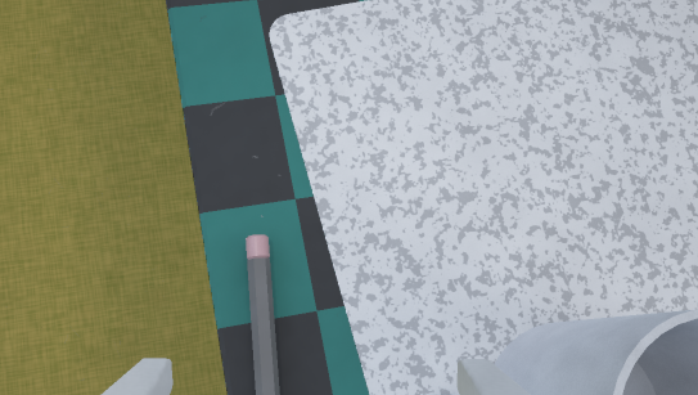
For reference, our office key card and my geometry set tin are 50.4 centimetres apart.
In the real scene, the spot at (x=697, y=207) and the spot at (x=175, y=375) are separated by 82.1 centimetres, point to point.
